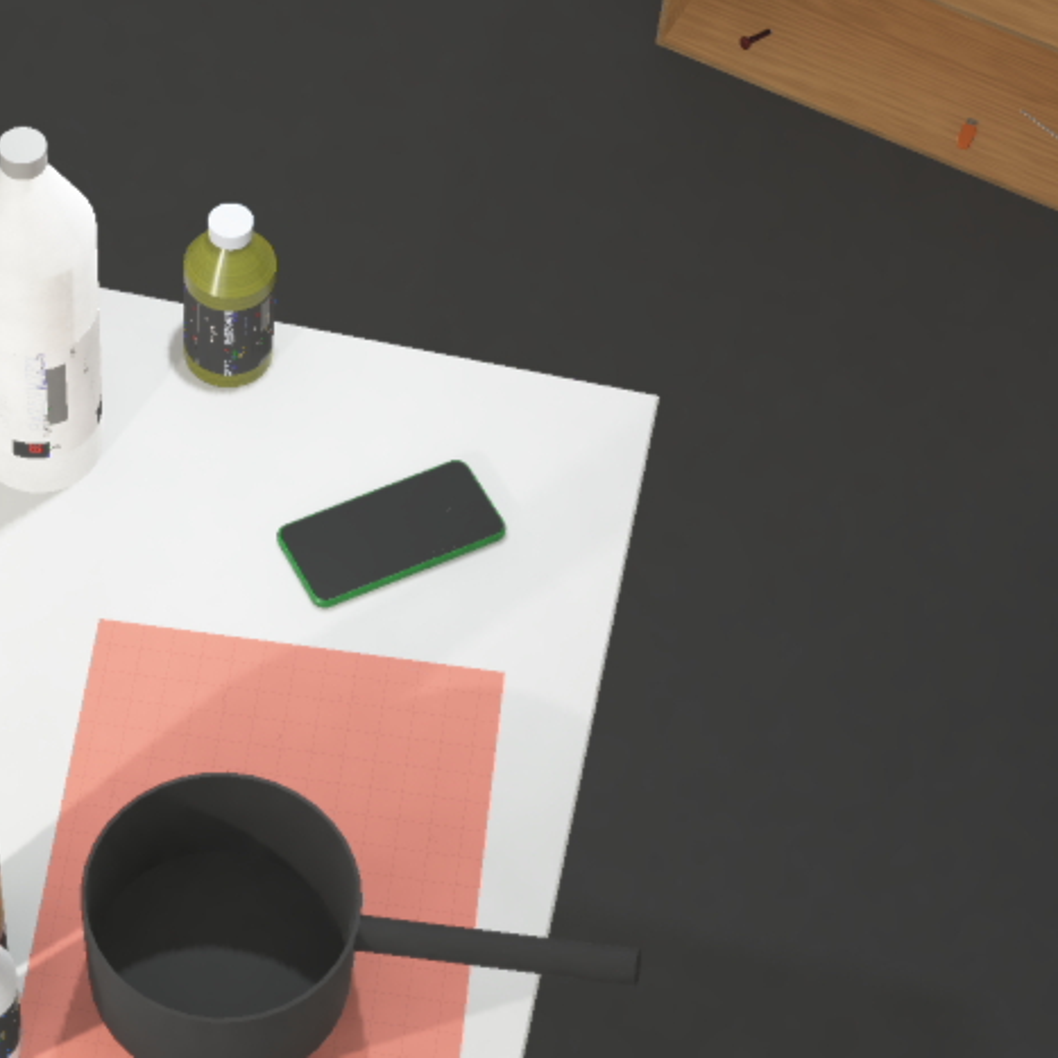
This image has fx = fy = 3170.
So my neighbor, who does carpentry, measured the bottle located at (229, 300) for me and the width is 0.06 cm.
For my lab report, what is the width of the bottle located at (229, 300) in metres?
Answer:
About 0.06 m, going by the photo. Is 0.06 cm a typo?
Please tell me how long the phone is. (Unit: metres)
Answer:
0.14 m
